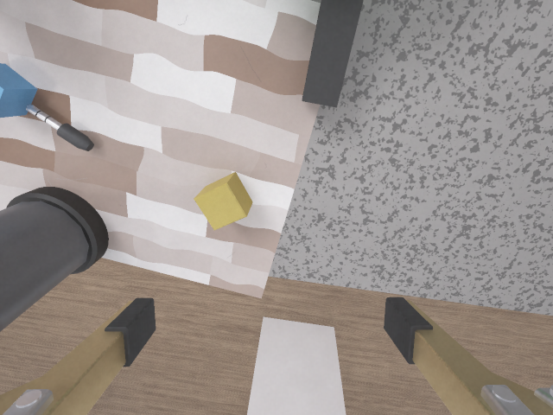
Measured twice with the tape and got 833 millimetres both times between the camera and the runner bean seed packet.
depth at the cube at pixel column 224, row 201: 211 millimetres
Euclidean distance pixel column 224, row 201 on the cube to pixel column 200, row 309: 1532 millimetres
